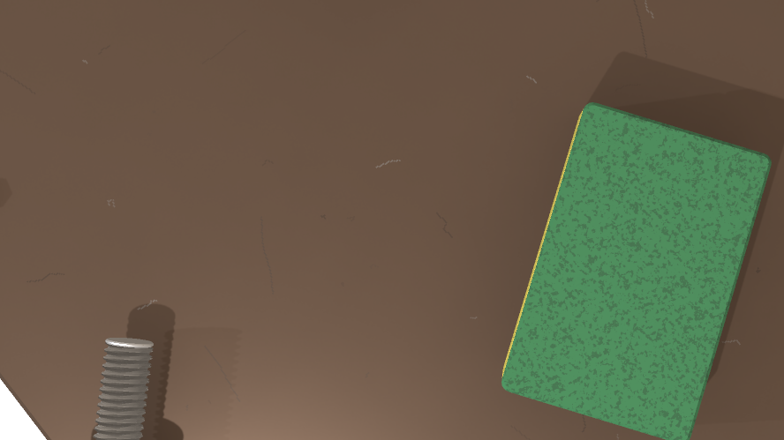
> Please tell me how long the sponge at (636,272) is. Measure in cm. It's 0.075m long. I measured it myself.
7.5 cm
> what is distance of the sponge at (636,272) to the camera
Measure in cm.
about 34.1 cm
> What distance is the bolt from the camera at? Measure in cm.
about 35.3 cm
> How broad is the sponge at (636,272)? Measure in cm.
about 4.9 cm
